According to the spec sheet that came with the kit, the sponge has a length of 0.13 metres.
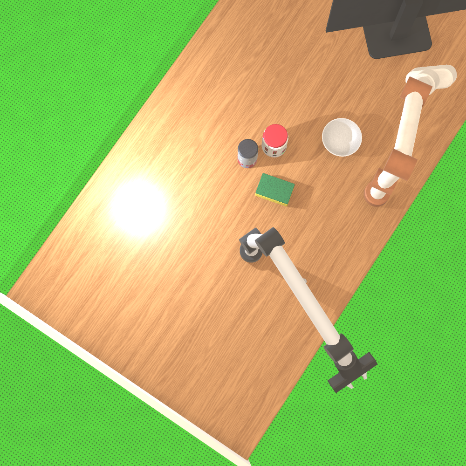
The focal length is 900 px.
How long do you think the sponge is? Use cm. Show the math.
Physical size ≈ 13.0 cm (as stated)
There's nothing to calculate: the length is 13.0 cm.
